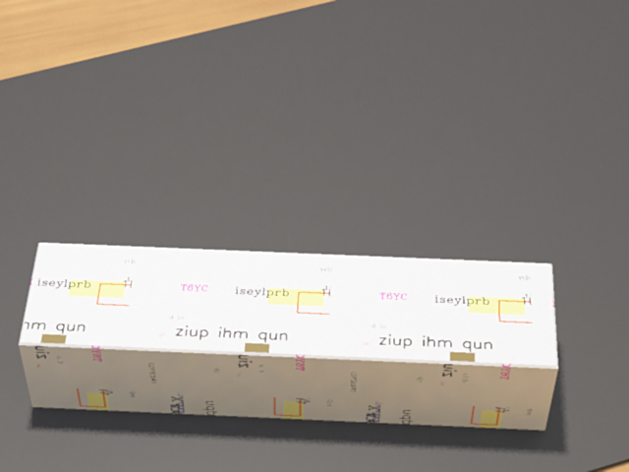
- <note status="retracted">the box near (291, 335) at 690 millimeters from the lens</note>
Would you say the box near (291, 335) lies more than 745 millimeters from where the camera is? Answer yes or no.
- no
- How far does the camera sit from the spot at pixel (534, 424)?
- 593 millimeters
